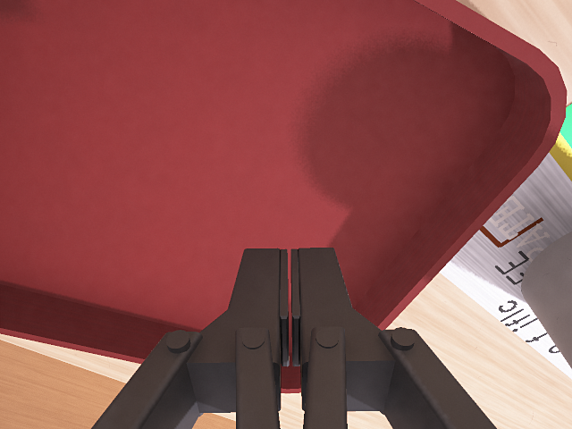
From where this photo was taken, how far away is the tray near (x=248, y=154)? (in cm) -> Somewhere near 16.8 centimeters.
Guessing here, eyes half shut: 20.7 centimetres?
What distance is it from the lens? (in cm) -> Its depth is about 16.8 centimeters.
